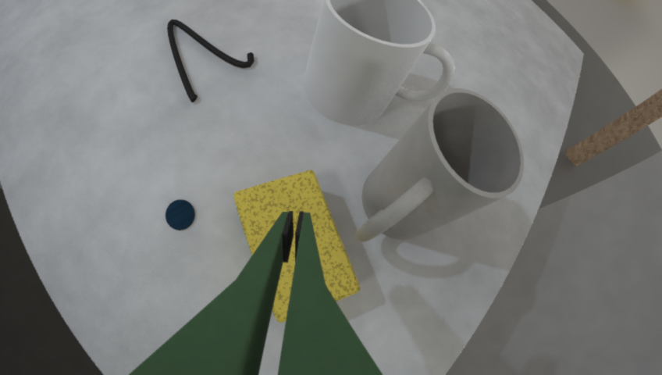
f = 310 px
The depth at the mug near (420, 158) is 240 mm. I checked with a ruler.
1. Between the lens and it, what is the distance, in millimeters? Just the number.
240
